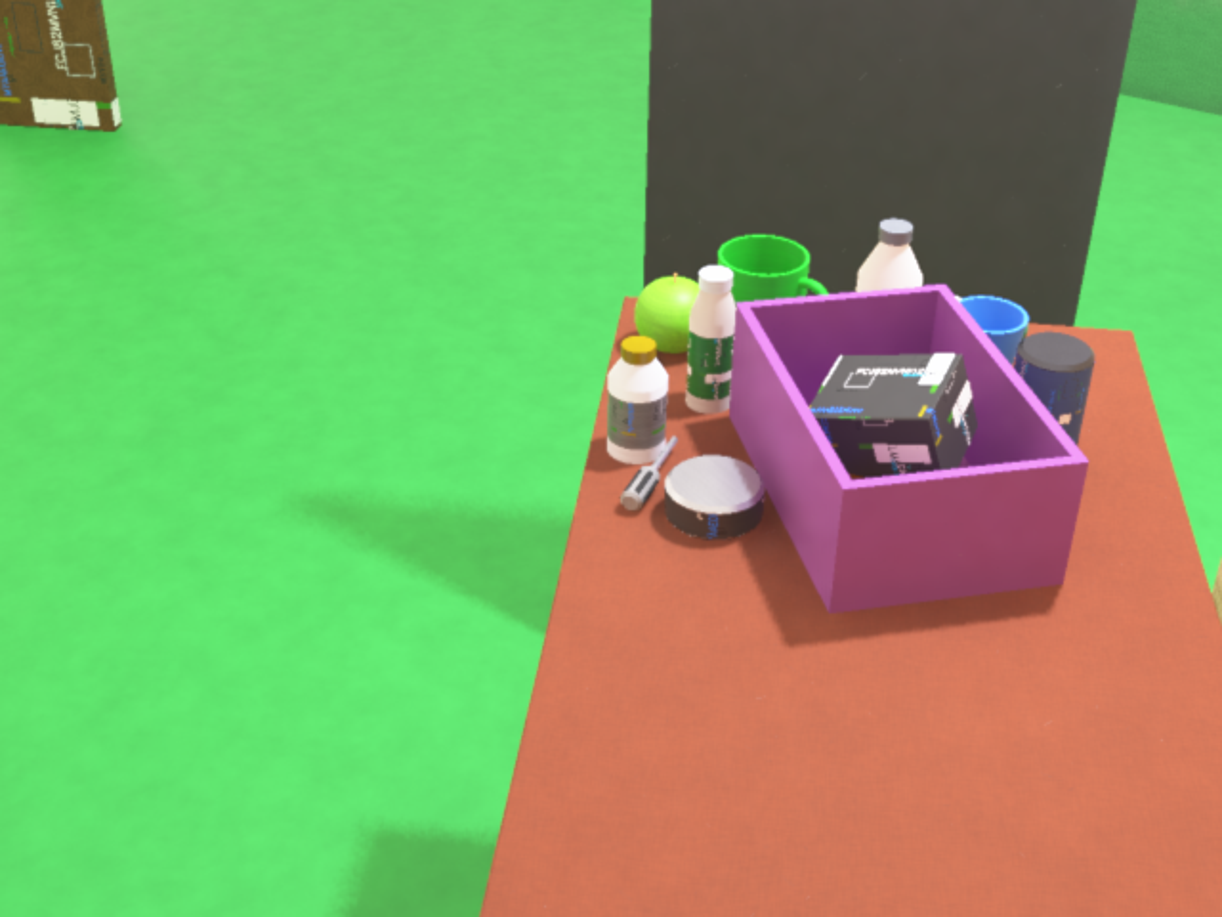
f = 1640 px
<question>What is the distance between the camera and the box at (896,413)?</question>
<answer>1.32 m</answer>
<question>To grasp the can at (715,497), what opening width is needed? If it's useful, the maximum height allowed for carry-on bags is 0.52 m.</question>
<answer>0.08 m</answer>
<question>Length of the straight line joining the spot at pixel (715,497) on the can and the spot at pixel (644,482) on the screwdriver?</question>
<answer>0.07 m</answer>
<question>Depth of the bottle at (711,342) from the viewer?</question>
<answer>1.51 m</answer>
